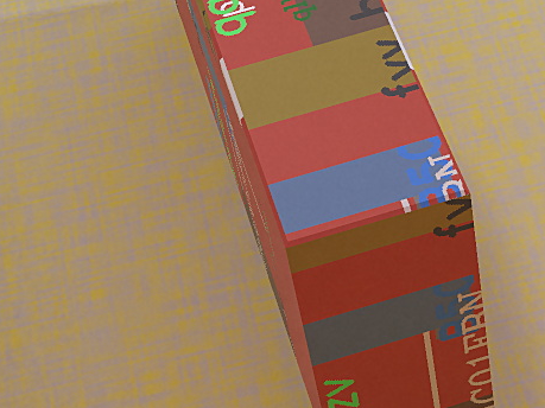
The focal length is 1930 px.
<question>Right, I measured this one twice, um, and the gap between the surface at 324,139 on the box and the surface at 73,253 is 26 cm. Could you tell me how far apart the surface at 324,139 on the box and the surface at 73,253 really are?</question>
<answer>26 cm</answer>
